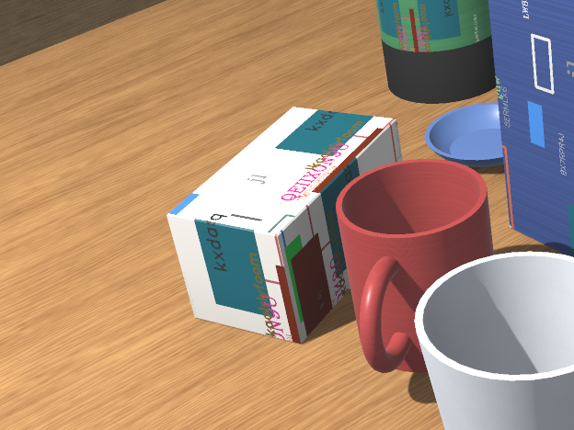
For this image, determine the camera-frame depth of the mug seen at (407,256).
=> 51.9 centimeters.
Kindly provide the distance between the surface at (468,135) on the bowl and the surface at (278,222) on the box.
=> 22.4 centimeters.
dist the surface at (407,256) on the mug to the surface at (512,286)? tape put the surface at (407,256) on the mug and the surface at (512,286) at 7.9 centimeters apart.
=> 7.9 centimeters.
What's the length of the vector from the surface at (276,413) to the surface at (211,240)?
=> 9.2 centimeters.
